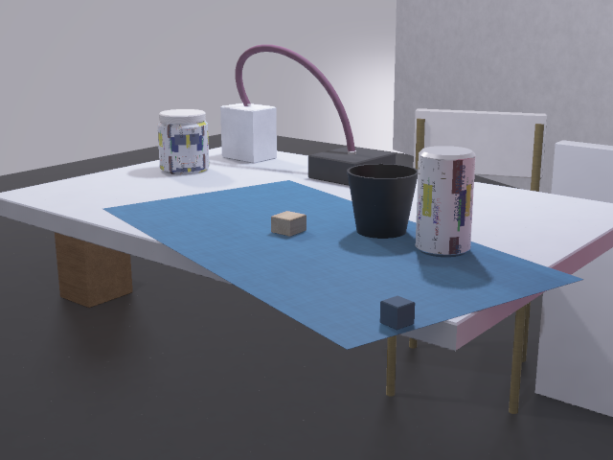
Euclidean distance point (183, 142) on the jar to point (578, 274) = 1494 mm
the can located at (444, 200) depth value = 962 mm
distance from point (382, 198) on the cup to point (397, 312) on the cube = 287 mm
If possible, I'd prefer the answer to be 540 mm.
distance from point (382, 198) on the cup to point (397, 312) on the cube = 287 mm
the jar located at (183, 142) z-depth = 1401 mm
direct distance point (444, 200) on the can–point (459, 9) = 4951 mm
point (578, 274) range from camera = 2467 mm
